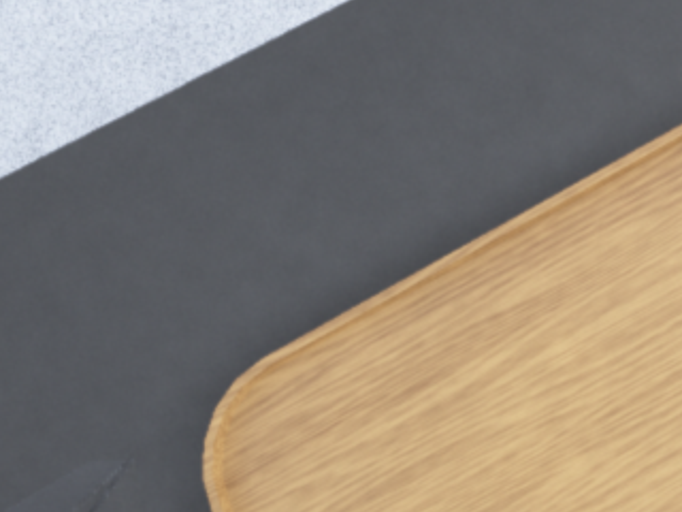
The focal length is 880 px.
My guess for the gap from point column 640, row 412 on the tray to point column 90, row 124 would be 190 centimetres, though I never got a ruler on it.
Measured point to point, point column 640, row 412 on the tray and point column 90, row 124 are 132.3 centimetres apart.
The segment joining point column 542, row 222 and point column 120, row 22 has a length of 132.1 centimetres.
